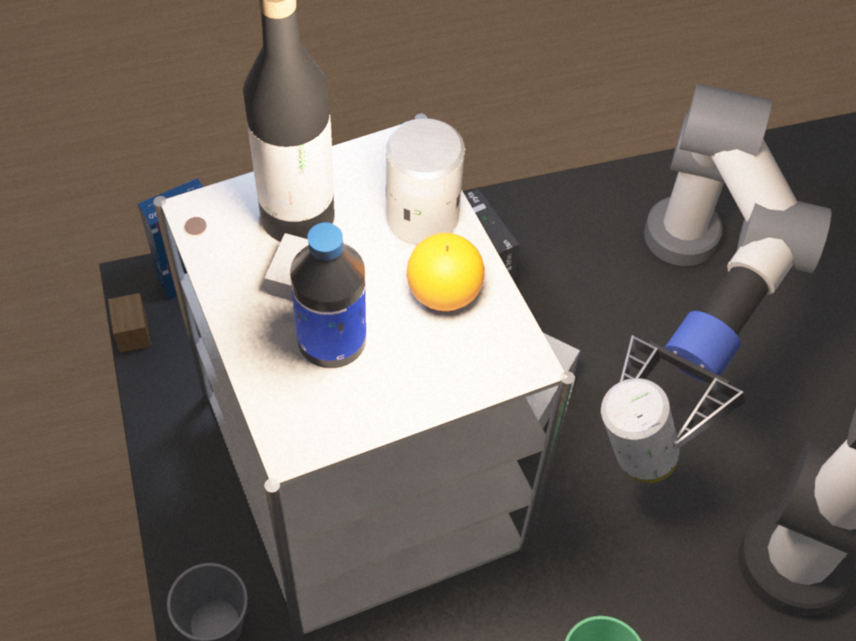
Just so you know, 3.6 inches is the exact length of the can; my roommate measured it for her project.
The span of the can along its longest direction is 3.6 inches.
